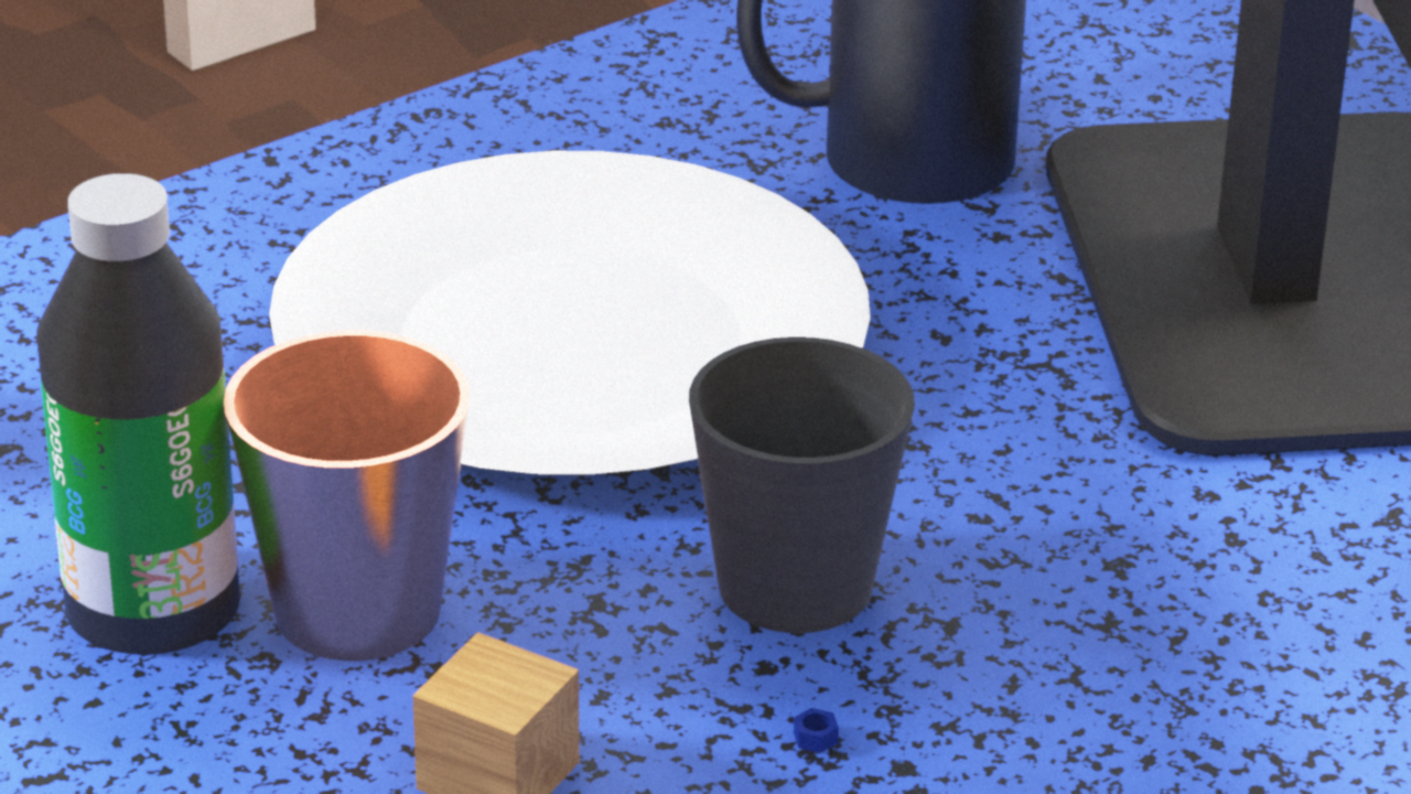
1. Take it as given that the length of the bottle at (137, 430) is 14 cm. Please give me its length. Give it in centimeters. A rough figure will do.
14 cm
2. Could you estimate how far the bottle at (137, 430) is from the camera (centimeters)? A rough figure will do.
100 cm
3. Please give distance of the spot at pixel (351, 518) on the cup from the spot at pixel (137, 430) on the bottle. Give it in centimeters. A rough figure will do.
6 cm
